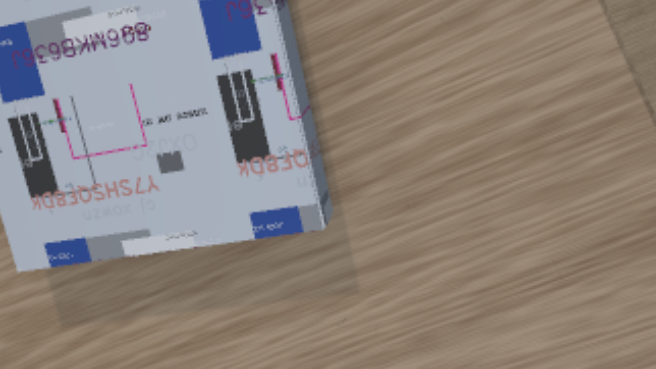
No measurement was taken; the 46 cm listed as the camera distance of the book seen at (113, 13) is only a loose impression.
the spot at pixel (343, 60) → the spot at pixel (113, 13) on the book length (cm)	9.5
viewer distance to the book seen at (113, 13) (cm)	35.2
